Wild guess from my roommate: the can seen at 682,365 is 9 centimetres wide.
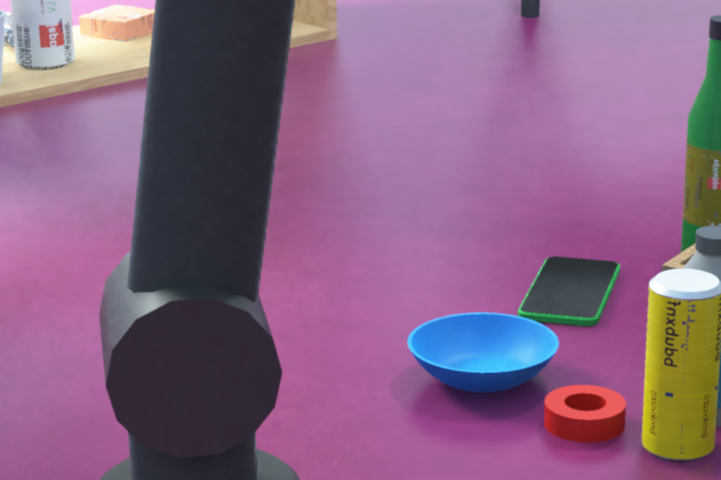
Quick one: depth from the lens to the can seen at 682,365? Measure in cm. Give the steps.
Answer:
Actual size ≈ 5.1 cm
Opposite edges: (646, 364), (718, 367)
Apparent size = √((718 - 646)² + (367 - 364)²) = 72 px
Focal length ≈ 1740 px
Depth = focal length · actual size / apparent size = 1740 · 5.1 / 72 = 123.2 cm
